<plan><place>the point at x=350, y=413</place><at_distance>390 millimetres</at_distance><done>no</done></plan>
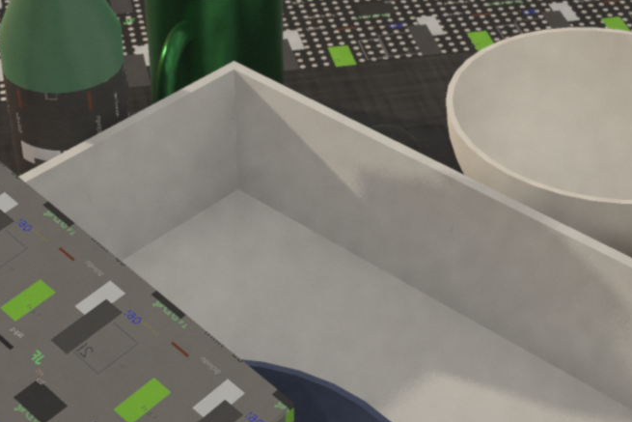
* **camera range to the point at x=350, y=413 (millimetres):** 527
